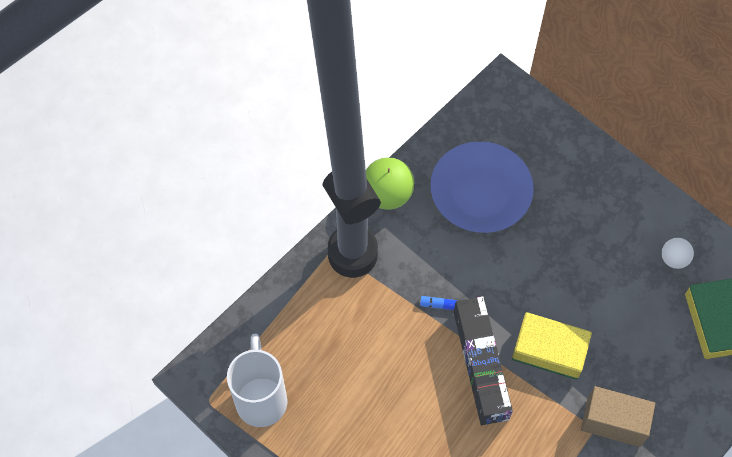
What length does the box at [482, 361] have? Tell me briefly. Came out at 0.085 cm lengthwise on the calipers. About 17 cm, going by the photo. Is 0.085 cm a typo?
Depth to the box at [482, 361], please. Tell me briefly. Roughly 152 cm.
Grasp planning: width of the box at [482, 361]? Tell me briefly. Around 4 cm across.
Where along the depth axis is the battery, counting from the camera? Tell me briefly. 159 cm from the camera.
